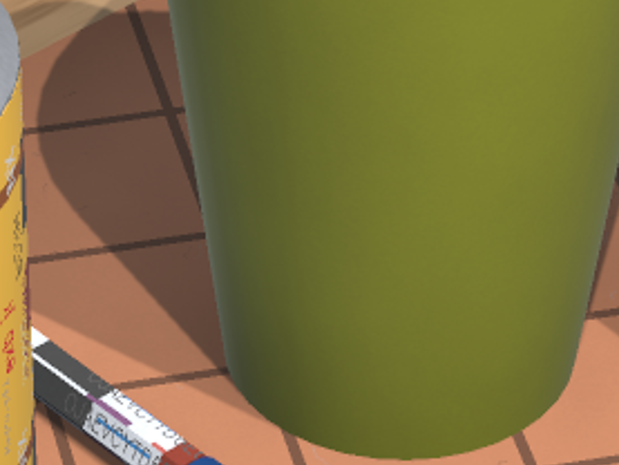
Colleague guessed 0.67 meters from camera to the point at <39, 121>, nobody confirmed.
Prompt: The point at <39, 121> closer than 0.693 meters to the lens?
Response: no

